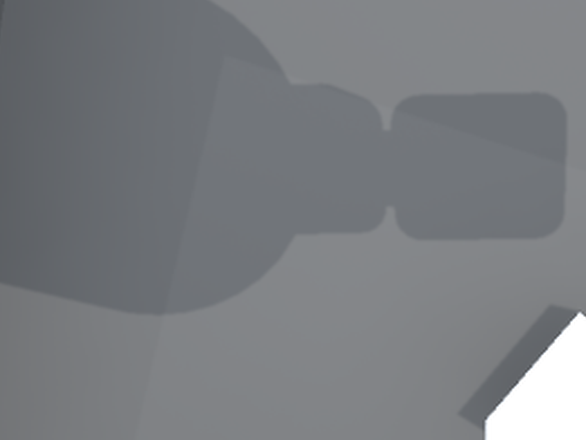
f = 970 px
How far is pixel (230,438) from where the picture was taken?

8.4 in

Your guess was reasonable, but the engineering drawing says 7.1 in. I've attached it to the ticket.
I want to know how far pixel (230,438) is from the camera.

7.1 in

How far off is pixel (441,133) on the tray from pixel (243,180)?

1.3 in

